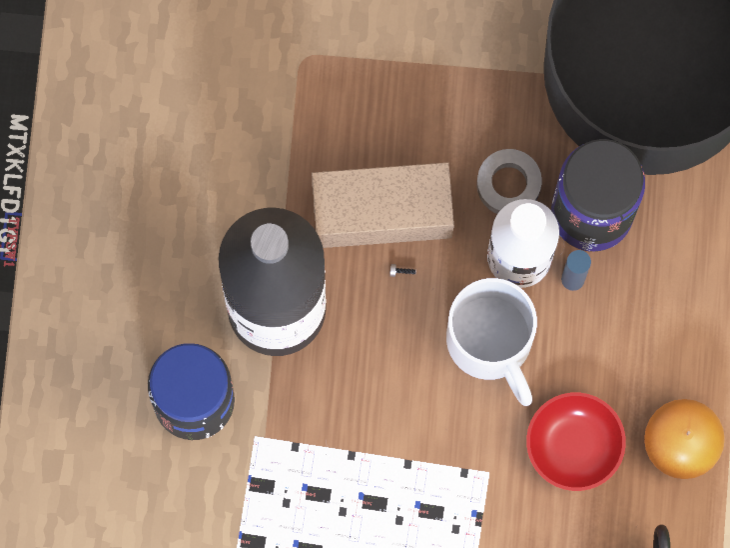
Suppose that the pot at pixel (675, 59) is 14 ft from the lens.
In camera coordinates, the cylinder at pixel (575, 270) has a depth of 13.5 ft.
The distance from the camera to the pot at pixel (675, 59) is 14 ft.
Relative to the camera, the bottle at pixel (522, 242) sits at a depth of 13.3 ft.
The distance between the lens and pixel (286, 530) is 13.7 ft.
